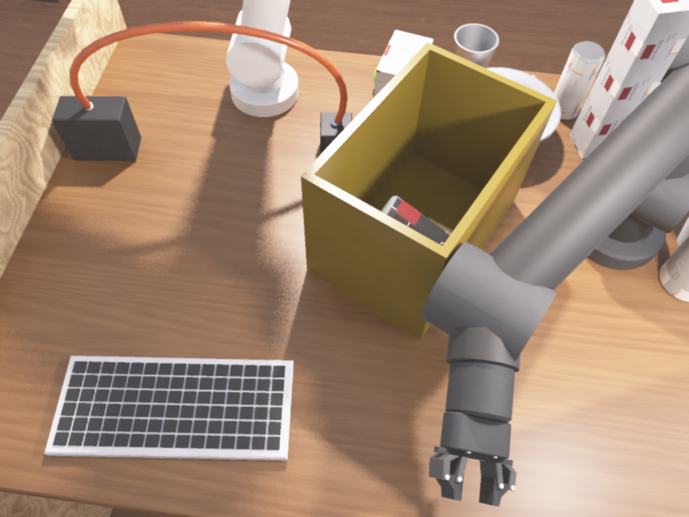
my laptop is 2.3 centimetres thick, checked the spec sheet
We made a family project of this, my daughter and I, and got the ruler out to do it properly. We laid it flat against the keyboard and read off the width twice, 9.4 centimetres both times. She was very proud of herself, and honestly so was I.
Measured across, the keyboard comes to 9.4 centimetres.
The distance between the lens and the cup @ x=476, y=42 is 79.3 centimetres.
